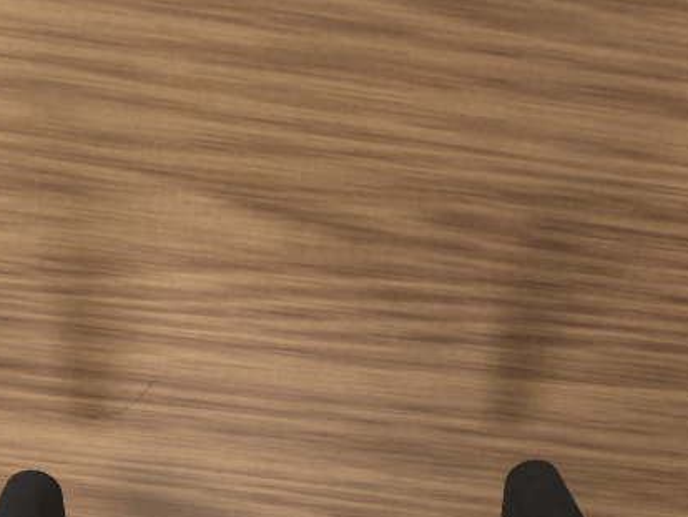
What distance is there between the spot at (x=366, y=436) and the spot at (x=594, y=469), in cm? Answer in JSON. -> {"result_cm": 4.1}
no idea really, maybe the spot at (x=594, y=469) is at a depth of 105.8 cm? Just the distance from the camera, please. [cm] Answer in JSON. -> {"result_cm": 13.7}
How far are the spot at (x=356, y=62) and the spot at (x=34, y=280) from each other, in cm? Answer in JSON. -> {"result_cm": 6}
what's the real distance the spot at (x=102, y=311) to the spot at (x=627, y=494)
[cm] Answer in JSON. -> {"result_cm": 9.7}
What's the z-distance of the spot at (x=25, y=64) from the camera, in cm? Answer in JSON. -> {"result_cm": 10.4}
